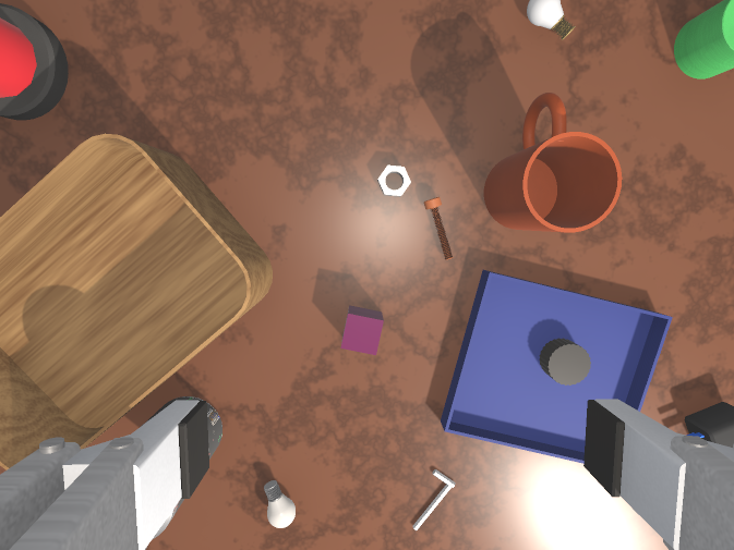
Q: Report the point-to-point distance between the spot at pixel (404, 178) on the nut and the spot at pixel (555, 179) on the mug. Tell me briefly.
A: About 0.138 meters apart.
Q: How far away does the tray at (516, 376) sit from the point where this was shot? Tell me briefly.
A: Depth: 0.427 meters.
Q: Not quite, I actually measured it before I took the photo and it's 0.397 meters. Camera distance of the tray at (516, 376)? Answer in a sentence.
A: That's 0.397 meters.
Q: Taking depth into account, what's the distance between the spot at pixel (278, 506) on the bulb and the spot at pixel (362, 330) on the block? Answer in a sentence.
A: It comes to 0.179 meters.
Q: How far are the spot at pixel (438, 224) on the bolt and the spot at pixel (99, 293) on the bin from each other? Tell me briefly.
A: 0.297 meters
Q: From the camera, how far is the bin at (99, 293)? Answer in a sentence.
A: It's 0.383 meters away.
